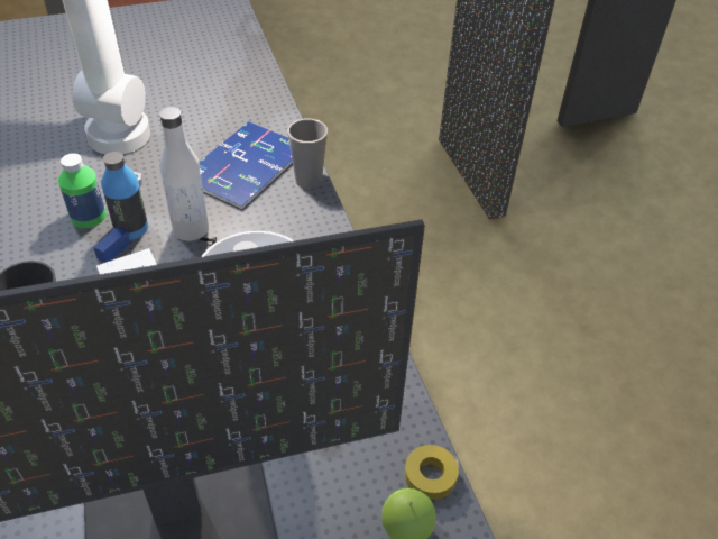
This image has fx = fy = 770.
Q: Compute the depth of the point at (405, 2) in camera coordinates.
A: 3.68 meters.
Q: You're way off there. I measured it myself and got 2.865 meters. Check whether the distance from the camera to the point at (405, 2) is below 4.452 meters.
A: Yes.
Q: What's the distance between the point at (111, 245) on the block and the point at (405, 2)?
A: 2.201 meters.
